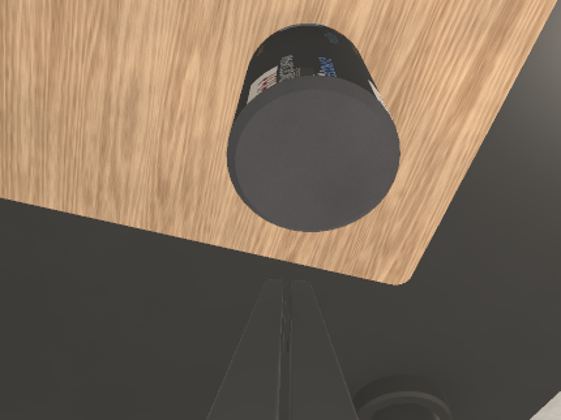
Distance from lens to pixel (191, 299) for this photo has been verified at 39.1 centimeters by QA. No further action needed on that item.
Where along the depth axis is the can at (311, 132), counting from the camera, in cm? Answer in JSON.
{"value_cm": 19.3}
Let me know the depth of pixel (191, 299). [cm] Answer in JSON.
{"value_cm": 39.1}
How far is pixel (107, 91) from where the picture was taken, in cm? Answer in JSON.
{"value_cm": 29.9}
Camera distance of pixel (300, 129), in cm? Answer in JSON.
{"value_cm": 19.2}
